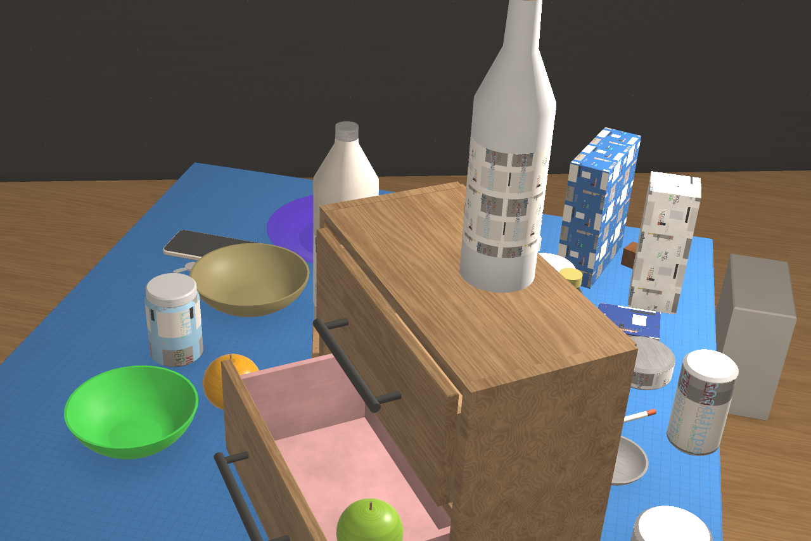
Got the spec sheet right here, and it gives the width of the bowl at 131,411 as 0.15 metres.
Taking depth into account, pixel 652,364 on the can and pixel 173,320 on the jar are 0.62 metres apart.
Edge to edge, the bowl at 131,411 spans 0.15 metres.
